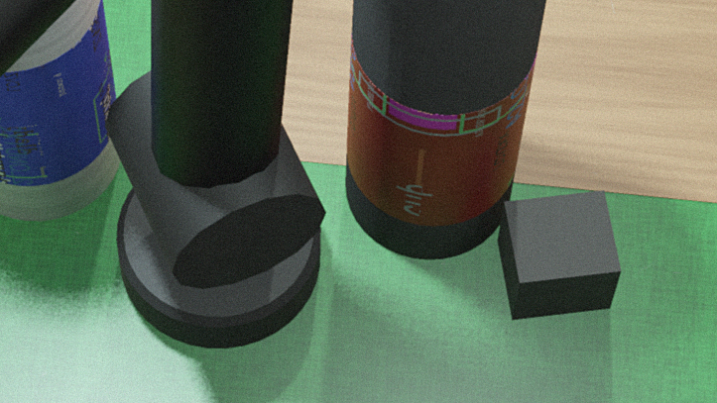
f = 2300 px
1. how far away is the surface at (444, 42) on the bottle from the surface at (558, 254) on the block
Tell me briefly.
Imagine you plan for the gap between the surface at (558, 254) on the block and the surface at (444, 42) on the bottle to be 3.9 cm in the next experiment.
Close to 18.8 cm.
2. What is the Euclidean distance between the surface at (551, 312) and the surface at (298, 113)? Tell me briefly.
Around 17.6 cm.
